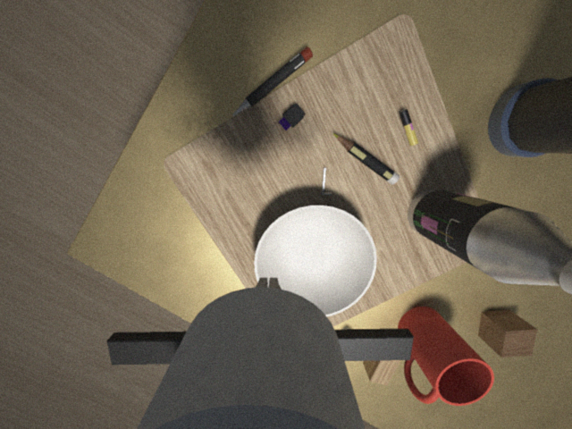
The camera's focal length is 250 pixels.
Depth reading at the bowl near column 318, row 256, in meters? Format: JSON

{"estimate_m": 0.356}

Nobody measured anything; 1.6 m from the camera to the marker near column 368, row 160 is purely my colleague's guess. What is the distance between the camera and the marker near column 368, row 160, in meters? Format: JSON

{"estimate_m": 0.313}

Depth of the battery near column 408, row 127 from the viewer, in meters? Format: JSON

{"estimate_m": 0.309}

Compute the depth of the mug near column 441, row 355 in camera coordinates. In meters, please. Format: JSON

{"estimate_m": 0.306}

